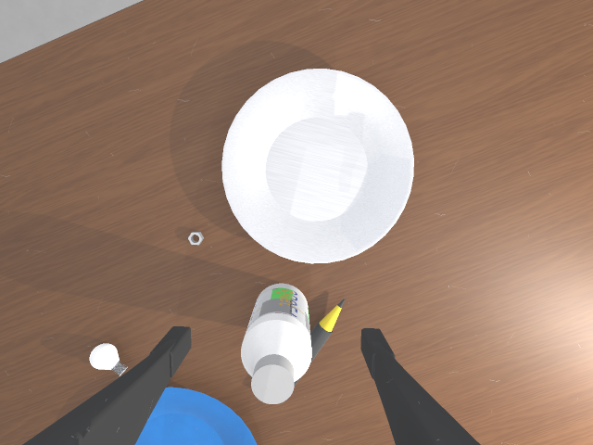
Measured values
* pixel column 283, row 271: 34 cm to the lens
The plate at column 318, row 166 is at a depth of 32.1 cm.
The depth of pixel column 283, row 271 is 34 cm.
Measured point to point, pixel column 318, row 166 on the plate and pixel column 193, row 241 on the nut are 15.2 cm apart.
